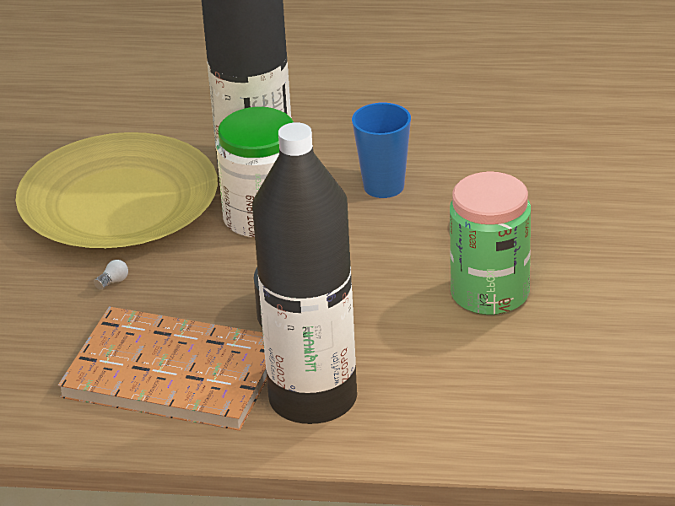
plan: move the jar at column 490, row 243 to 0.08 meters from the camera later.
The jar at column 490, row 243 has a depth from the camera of 2.04 meters.
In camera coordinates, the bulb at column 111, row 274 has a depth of 2.16 meters.
